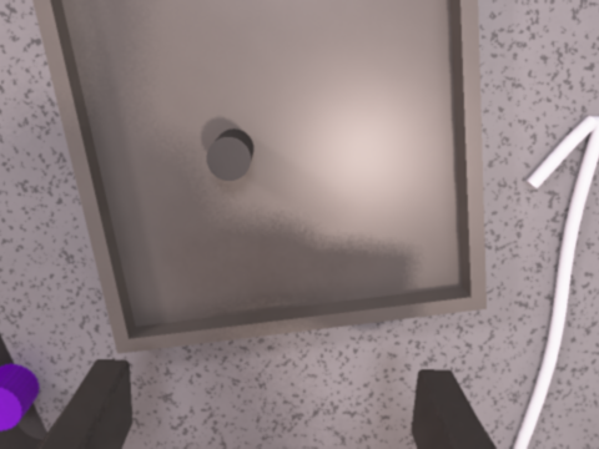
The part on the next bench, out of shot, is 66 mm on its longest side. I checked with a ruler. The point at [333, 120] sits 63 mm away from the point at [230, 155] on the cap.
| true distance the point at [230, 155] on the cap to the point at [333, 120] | 63 mm |
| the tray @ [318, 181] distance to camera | 286 mm |
